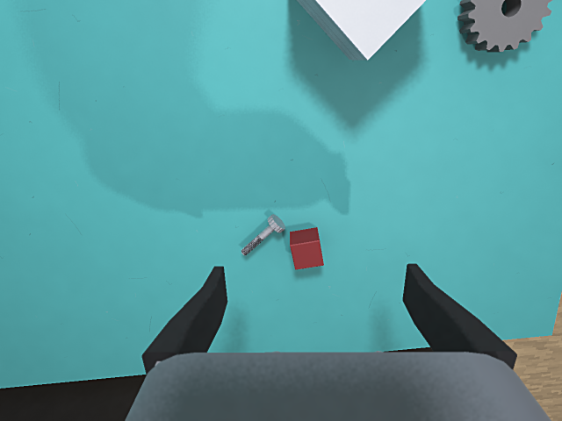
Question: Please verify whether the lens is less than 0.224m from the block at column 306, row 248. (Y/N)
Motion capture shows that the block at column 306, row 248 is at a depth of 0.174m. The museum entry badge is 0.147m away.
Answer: Y.

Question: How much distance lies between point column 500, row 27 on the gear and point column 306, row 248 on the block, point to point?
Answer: 0.126m.

